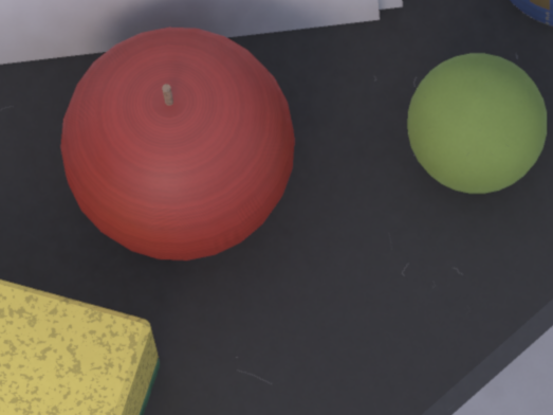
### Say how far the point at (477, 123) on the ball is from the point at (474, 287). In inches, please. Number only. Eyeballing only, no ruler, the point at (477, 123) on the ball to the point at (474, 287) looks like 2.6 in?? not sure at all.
2.2

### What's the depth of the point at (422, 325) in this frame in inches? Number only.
44.9

